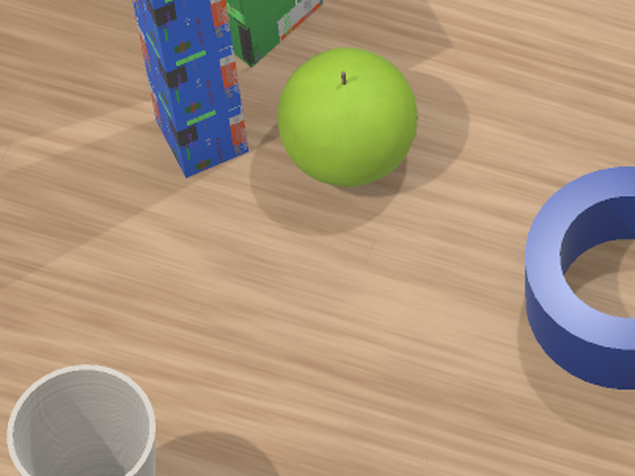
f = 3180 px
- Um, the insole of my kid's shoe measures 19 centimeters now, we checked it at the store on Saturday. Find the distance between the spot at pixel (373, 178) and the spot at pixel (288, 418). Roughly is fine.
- About 14 centimeters.
